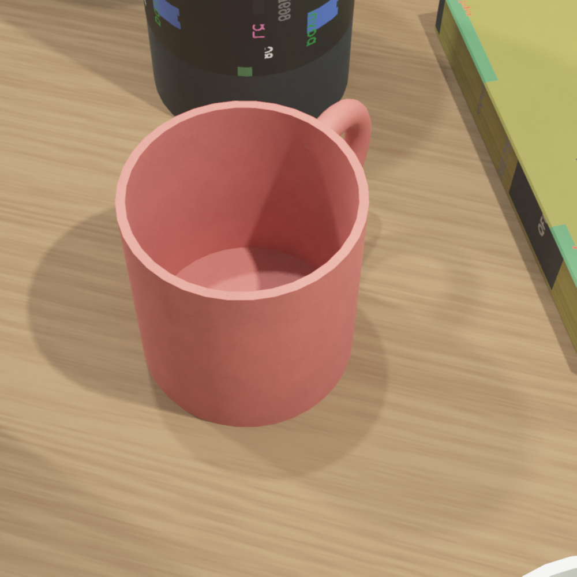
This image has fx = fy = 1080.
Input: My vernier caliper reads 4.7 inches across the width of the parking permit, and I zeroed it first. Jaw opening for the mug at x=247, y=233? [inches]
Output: 3 inches
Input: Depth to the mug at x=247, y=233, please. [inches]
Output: 16.6 inches
